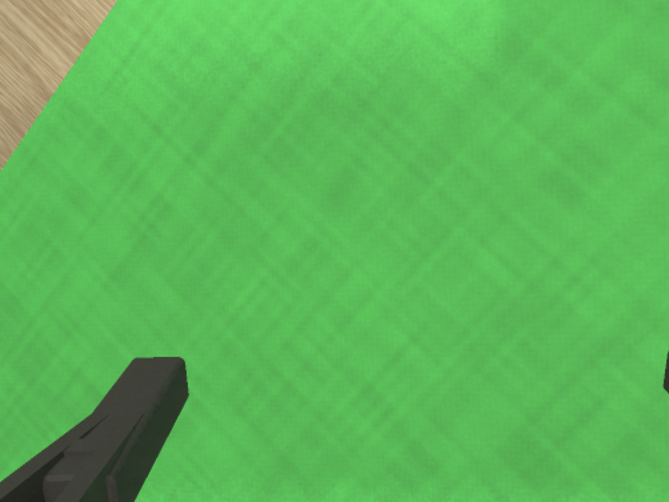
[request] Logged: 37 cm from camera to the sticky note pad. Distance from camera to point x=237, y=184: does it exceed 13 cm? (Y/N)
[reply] Y
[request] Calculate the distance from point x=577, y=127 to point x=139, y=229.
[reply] The segment joining point x=577, y=127 and point x=139, y=229 has a length of 12.7 cm.
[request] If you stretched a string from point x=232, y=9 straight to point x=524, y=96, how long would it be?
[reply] Going straight from point x=232, y=9 to point x=524, y=96 covers 8.5 cm.
